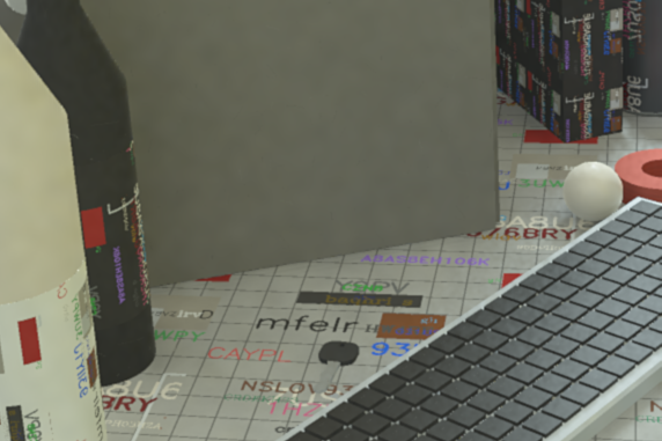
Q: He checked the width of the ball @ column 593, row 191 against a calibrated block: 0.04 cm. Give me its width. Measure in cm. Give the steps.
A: 0.04 cm can't be right, so I'll go by the picture.
Distance ≈ 119.2 cm
Endpoints: (563, 191), (622, 191)
Apparent span = 622 - 563 = 59 px
Focal length ≈ 1700 px
Physical span = distance · apparent span / focal length = 119.2 · 59 / 1700 = 4.1 cm
